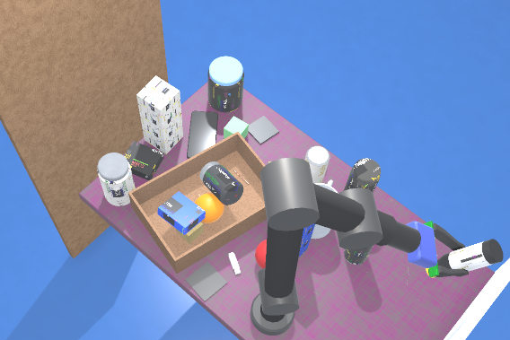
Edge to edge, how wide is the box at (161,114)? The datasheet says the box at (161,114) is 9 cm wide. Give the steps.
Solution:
Actual size = 9.0 cm (given)
There's nothing to calculate: the width is 9.0 cm.
